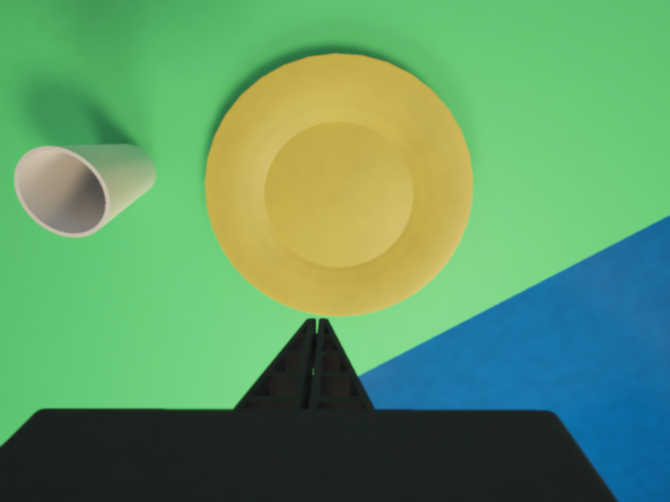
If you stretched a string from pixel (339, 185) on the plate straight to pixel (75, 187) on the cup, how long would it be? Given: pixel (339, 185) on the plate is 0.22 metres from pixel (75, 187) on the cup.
0.22 metres

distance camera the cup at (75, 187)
0.306 metres

